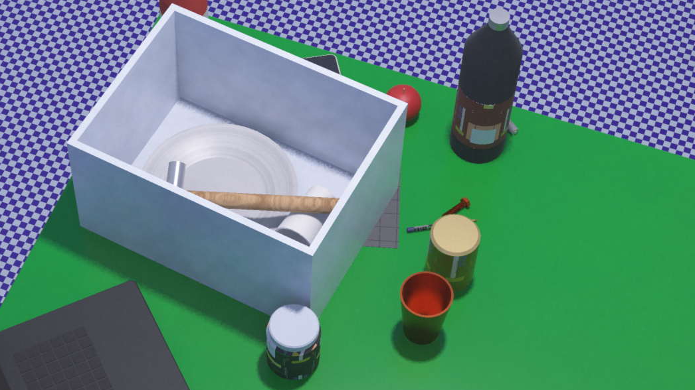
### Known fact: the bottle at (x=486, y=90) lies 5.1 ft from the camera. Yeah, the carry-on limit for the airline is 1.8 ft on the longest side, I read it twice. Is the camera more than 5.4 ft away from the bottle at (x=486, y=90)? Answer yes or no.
No

